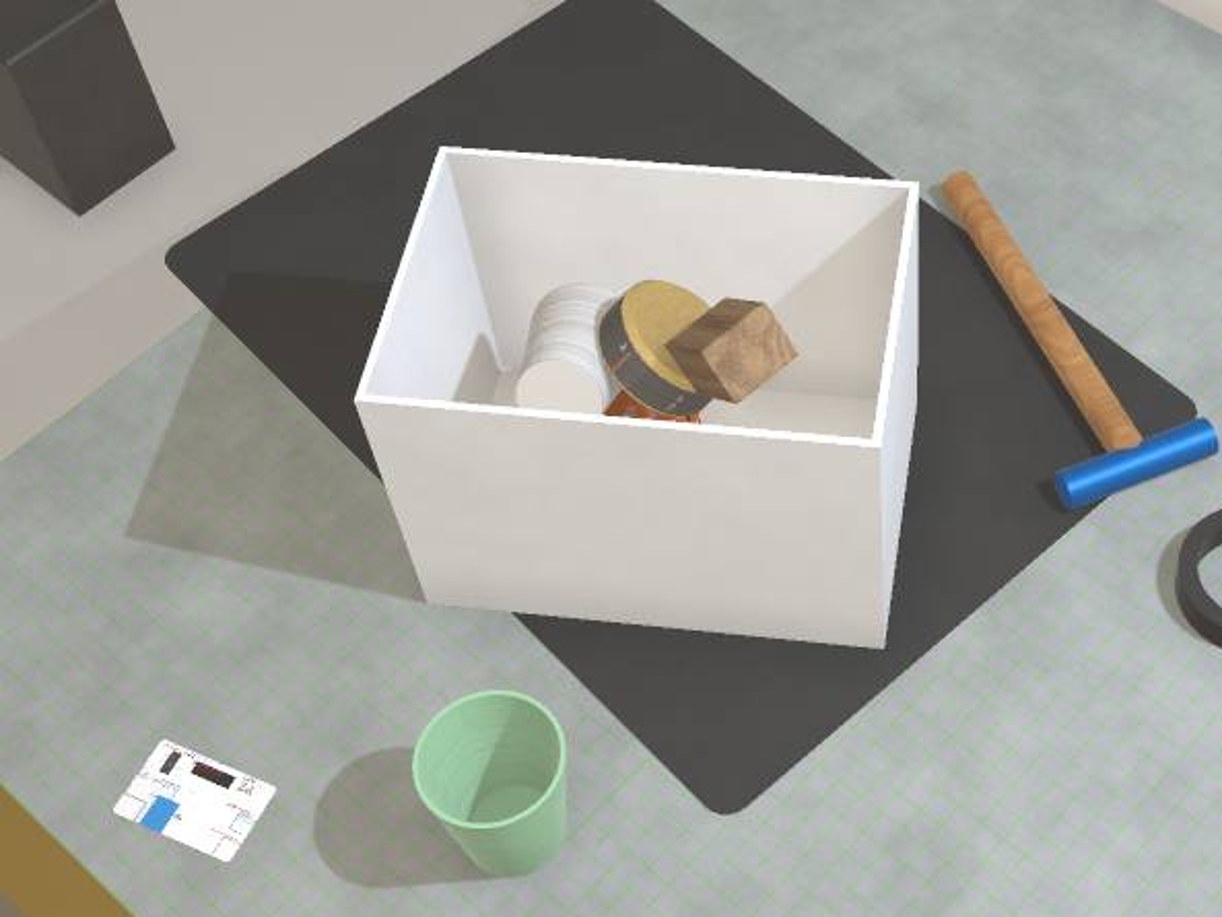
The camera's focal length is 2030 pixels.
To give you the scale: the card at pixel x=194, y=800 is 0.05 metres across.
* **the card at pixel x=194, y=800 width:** 0.05 metres
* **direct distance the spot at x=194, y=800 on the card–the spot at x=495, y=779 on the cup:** 0.18 metres
